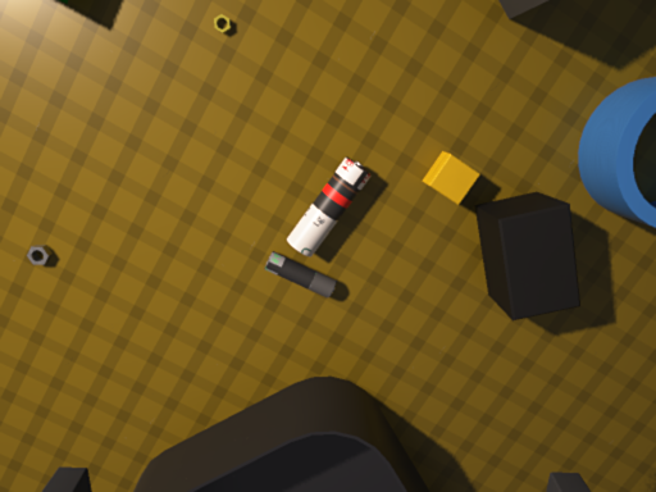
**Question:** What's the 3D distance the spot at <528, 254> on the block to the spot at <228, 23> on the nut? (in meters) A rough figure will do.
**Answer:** Around 0.24 meters

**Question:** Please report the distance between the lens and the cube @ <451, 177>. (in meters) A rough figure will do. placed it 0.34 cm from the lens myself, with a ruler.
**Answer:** That 0.34 cm doesn't fit this picture. I'd estimate 0.34 meters.

